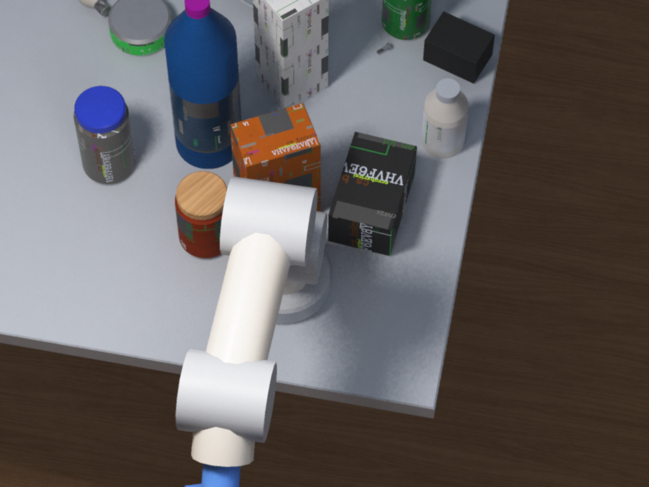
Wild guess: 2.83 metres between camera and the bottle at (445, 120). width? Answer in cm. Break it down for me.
Depth ≈ 265.7 cm
Edges: (423, 116), (466, 120)
Size in the image = √((466 − 423)² + (120 − 116)²) = 43 px
Focal length ≈ 2080 px
Actual size = depth × size in the image ÷ focal length = 265.7 × 43 ÷ 2080 = 5.5 cm
